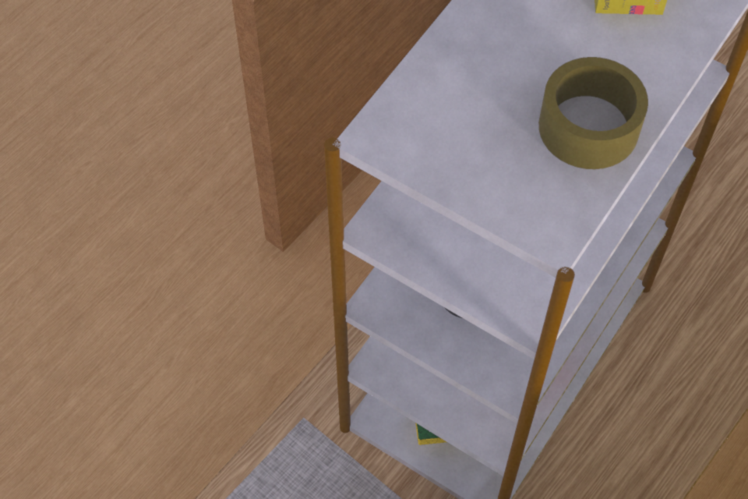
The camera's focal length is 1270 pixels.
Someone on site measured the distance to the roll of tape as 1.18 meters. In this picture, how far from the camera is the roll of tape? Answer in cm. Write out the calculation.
Distance from the camera = 118.0 cm, as given
Answer: 118.0 cm
